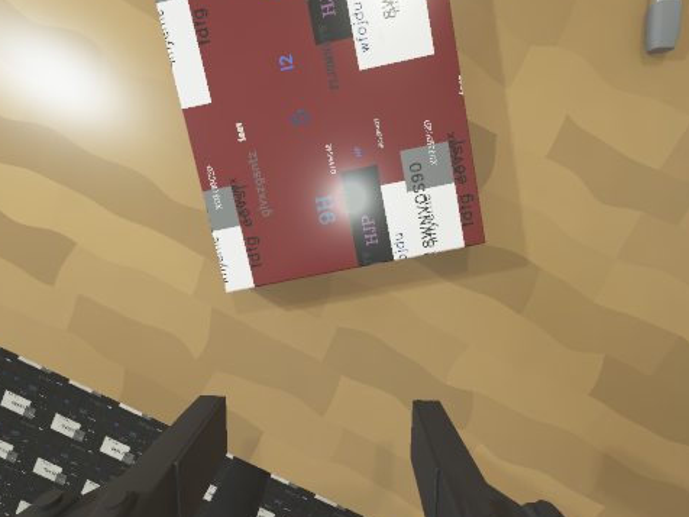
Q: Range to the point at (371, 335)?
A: about 20.1 centimetres
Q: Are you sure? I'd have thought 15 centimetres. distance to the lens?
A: about 20.1 centimetres
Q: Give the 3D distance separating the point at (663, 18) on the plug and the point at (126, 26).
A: about 29.6 centimetres
